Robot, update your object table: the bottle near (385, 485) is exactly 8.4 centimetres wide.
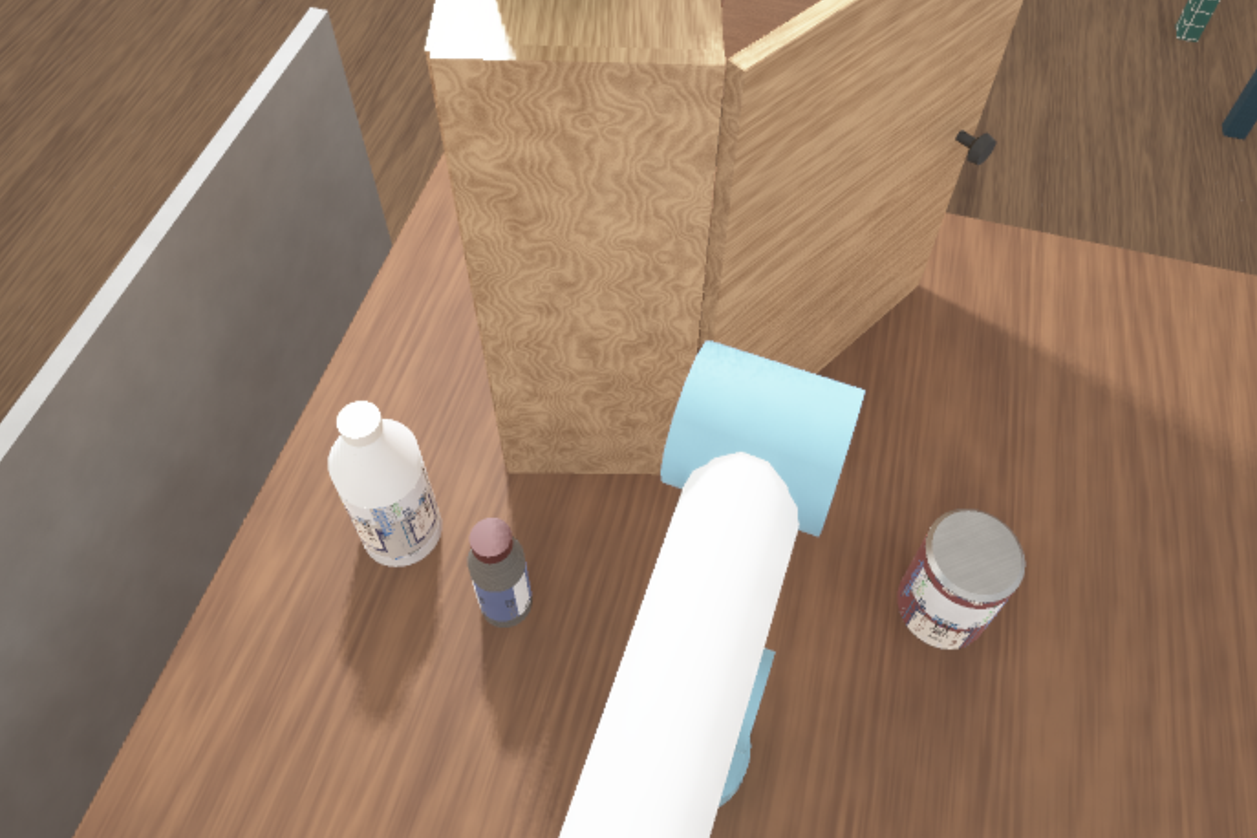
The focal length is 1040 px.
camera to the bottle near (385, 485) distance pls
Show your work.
Real span = 8.4 cm (from the question)
Endpoints: (341, 496), (424, 469)
Span in the image = √((424 - 341)² + (496 - 469)²) = 87 px
Depth = focal length · real span / span in the image = 1040 · 8.4 / 87 = 100.4 cm
